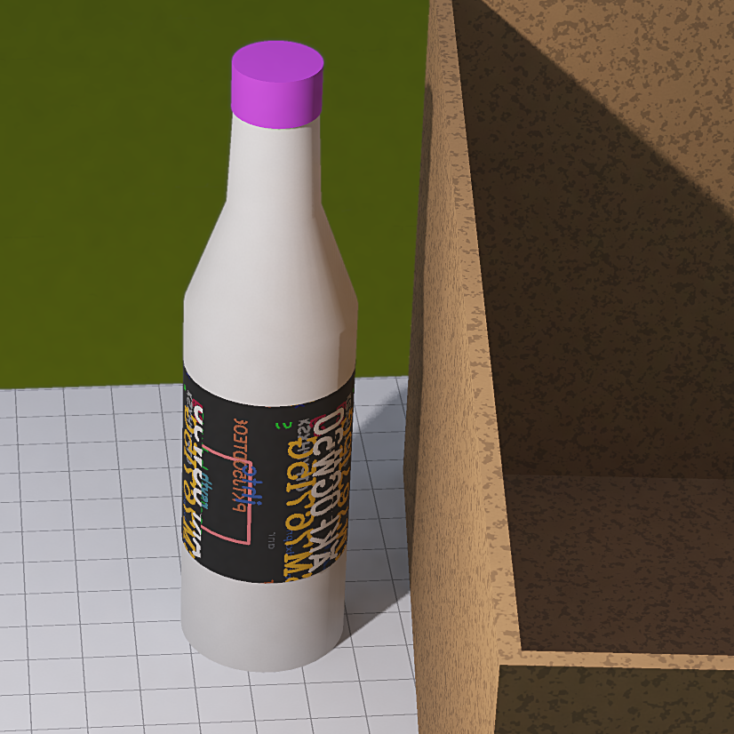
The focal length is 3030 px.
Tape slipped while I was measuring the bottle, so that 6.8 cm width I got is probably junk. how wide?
Maybe 5.9 cm.
